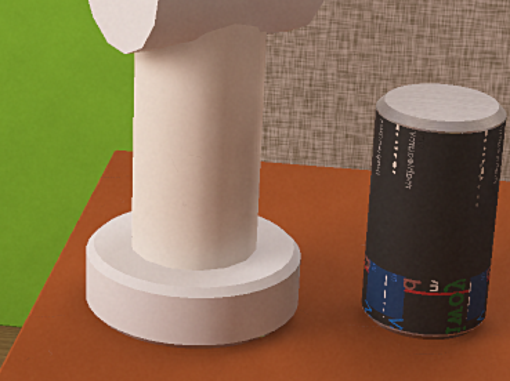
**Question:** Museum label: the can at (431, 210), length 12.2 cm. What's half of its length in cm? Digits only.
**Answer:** 6.1

